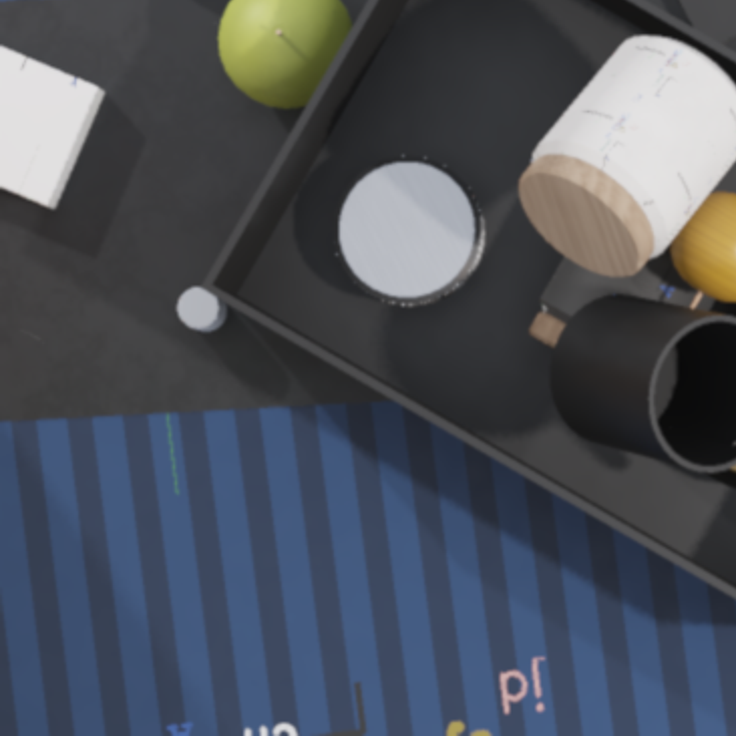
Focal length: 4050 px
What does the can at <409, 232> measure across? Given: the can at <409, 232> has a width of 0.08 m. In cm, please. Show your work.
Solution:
Actual span ≈ 8.0 cm (your figure)
No estimate is needed, so the answer is 8.0 cm.
